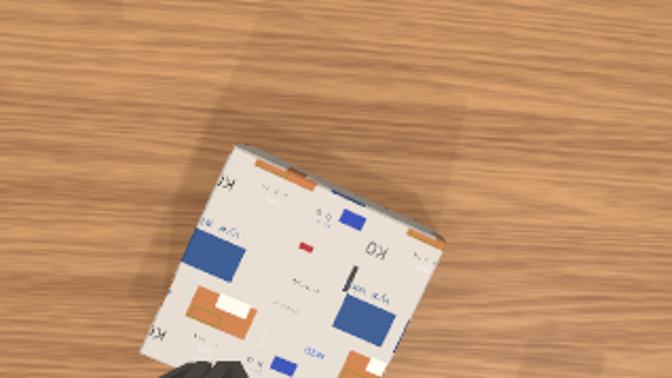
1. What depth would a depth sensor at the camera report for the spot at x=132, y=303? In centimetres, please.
approx. 24.4 cm
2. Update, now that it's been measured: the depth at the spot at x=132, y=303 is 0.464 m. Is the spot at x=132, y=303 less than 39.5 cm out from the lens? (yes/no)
no
